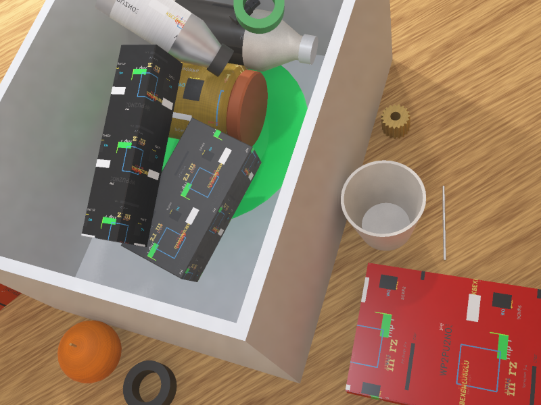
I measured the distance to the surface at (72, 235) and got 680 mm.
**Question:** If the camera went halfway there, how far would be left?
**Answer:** That would be 340 mm.

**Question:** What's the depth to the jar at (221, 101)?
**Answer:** That's 589 mm.

